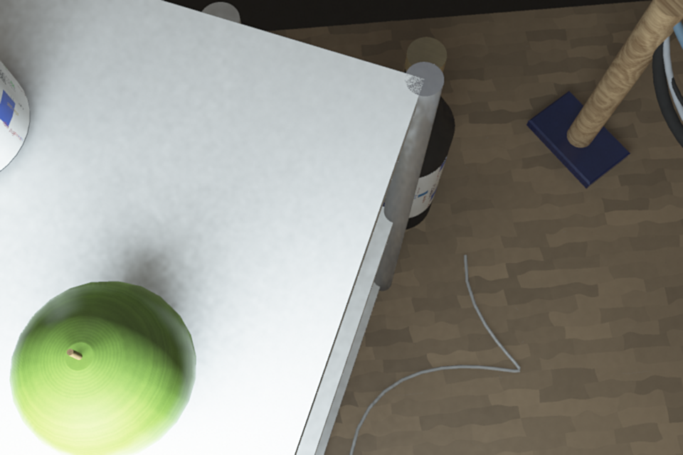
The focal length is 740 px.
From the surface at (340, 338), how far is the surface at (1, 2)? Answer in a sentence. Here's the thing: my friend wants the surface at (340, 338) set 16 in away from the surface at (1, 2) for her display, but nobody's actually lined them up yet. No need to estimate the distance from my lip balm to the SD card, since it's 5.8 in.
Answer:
As the crow flies, the surface at (340, 338) to the surface at (1, 2) is 12.6 in.
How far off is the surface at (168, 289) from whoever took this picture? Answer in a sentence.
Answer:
The z-distance from the camera to the surface at (168, 289) is 14.3 in.
